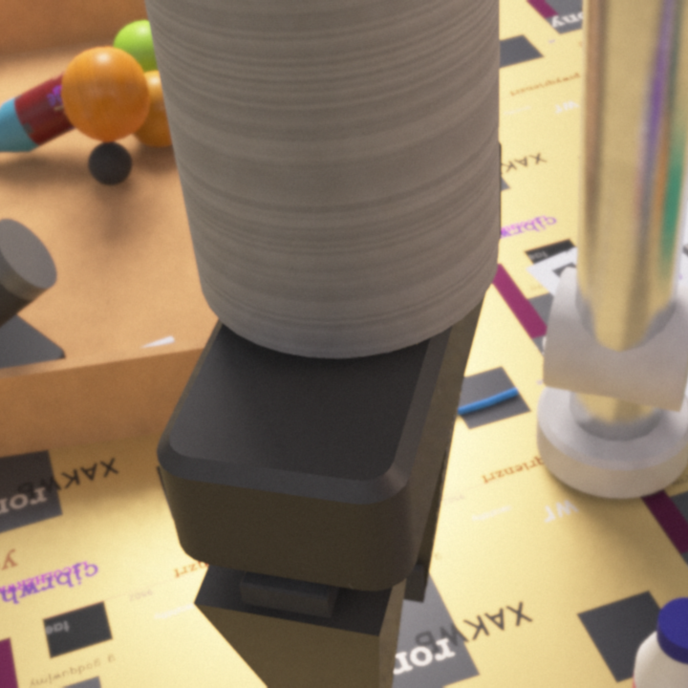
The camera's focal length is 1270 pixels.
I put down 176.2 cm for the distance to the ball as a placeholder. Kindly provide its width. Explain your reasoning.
Distance ≈ 112.5 cm
Edge pixels: (88, 163), (132, 163)
Apparent span = 132 − 88 = 44 px
Actual span = distance × apparent span / focal length = 112.5 × 44 / 1270 = 3.9 cm
